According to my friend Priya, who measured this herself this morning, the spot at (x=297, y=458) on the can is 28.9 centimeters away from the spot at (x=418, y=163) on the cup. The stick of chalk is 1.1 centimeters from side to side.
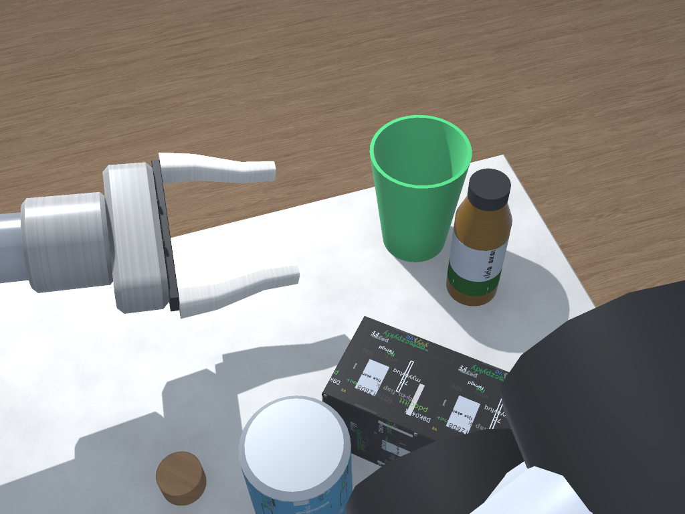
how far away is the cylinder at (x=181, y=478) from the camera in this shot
53 centimeters.
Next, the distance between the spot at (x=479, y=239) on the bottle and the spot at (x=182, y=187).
125.4 centimeters.
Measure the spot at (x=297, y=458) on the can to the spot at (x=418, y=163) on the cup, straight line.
28.9 centimeters.
